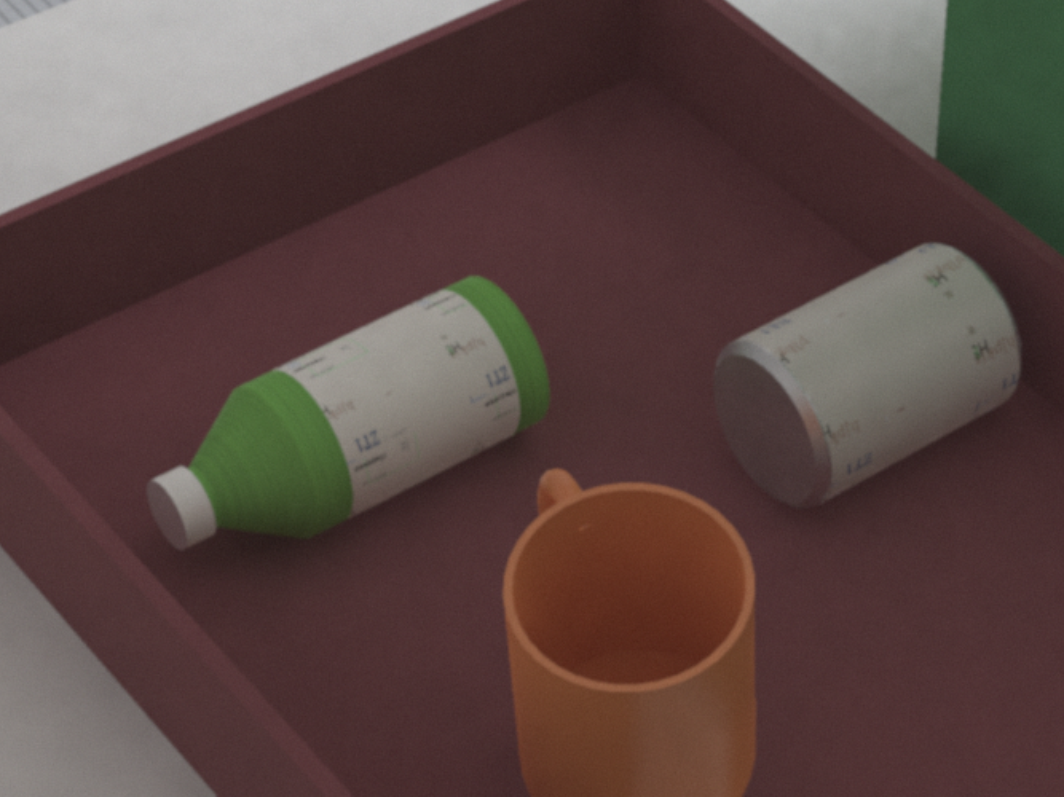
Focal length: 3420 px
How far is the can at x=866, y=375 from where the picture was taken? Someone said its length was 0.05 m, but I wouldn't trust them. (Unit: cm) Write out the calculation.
True span ≈ 12.6 cm
Edges: (730, 446), (1006, 304)
Apparent span = sqrt((1006 - 730)^2 + (446 - 304)^2) = 310 px
Depth = focal length * true span / apparent span = 3420 * 12.6 / 310 = 139.0 cm
